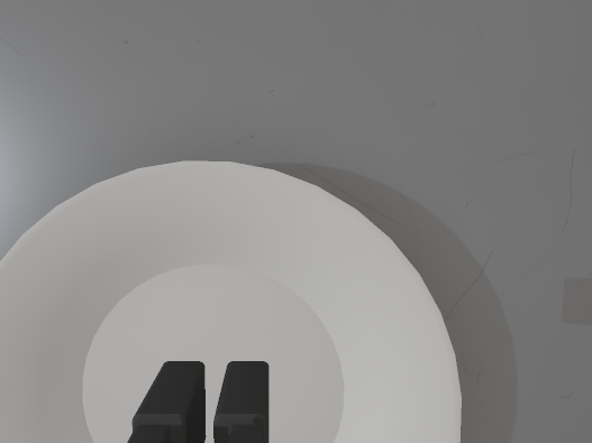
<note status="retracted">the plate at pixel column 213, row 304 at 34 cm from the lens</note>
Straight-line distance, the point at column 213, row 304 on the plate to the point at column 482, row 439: 12 cm.
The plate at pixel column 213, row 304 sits 19 cm from the camera.
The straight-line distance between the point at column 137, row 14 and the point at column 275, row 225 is 10 cm.
